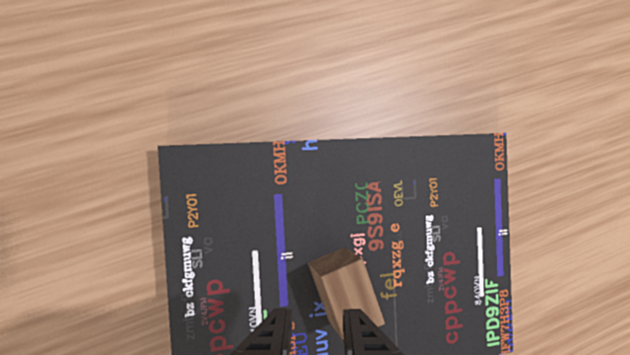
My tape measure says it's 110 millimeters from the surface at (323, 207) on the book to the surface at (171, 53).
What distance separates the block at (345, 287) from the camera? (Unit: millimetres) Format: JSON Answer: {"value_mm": 178}
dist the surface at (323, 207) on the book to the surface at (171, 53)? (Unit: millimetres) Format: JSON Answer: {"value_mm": 110}
